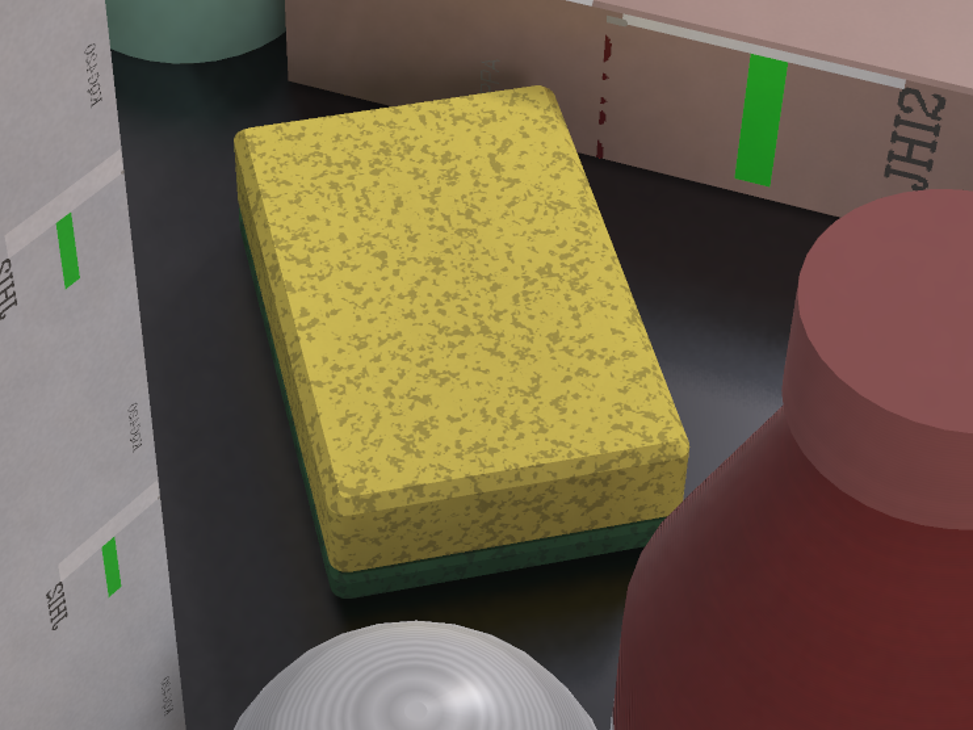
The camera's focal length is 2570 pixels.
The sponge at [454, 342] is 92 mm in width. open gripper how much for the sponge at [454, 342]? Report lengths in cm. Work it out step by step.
Actual size = 9.2 cm (from the question)
There's nothing to calculate: the width is 9.2 cm.
